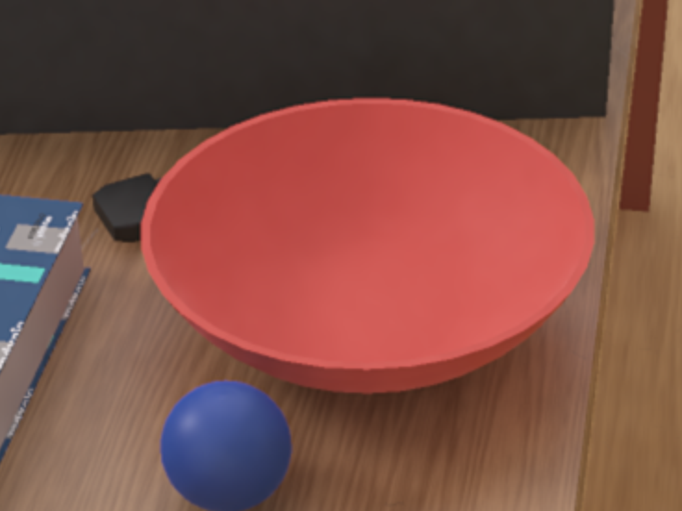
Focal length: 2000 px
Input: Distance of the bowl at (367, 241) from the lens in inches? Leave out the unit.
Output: 28.1
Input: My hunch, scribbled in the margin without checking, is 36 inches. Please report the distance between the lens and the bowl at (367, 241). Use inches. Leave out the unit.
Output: 28.1
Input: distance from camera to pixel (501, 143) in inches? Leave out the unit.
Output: 27.8
